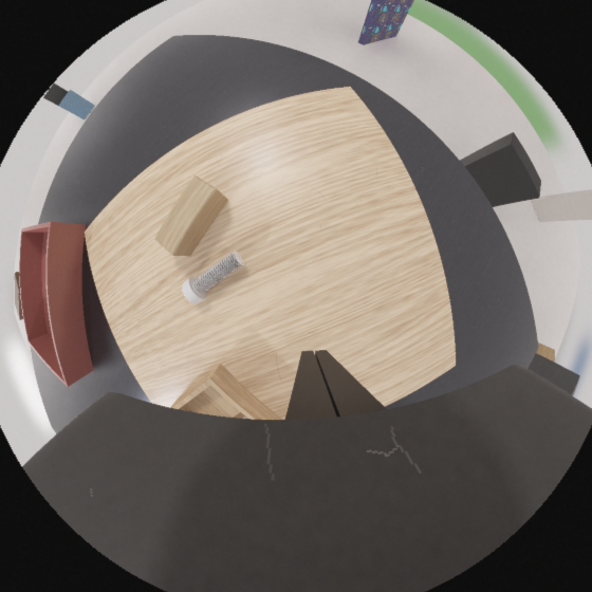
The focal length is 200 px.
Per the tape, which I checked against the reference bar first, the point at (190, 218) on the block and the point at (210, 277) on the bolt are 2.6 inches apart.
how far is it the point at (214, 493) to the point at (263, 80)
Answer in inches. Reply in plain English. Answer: 15.3 inches
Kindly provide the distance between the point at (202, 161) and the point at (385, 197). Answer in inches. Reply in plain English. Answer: 9.2 inches
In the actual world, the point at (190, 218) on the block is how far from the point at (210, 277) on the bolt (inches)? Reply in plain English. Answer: From what you told me, 2.6 inches.
